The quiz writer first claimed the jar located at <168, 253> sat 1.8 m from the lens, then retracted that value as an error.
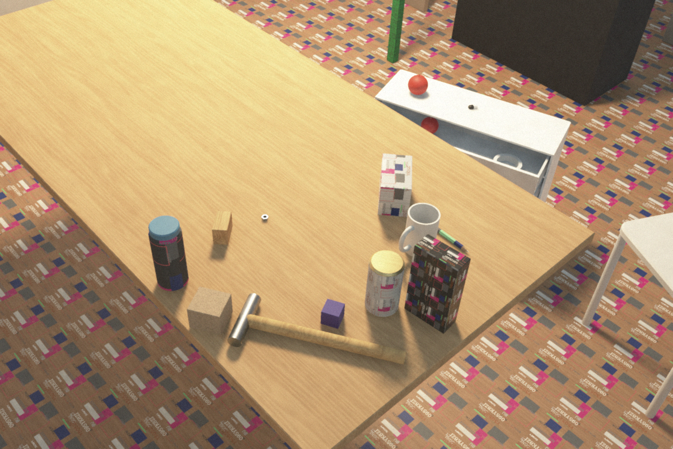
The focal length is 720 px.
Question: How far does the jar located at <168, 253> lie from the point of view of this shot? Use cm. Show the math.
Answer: Real span ≈ 5.8 cm
Edge pixels: (152, 256), (184, 250)
Apparent span = sqrt((184 - 152)^2 + (256 - 250)^2) = 33 px
Depth = focal length * real span / apparent span = 720 * 5.8 / 33 = 126.5 cm
